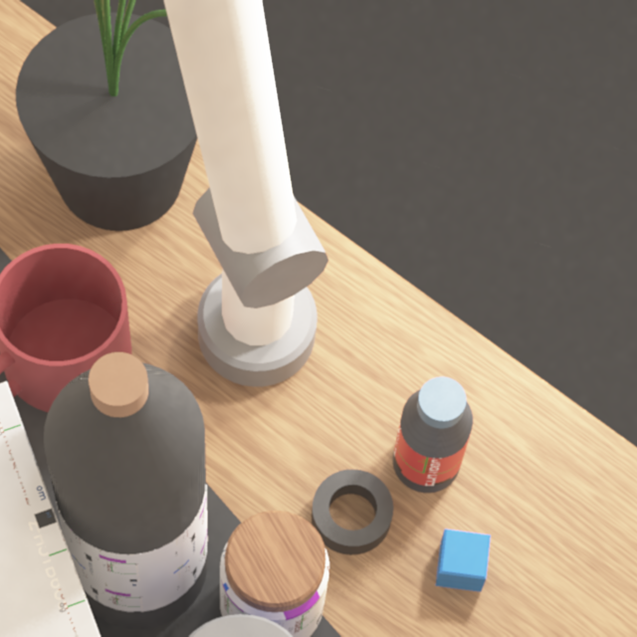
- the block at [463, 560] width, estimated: 1.2 in
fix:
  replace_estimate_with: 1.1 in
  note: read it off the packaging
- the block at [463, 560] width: 1.1 in
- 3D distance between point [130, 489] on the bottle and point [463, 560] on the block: 10.6 in
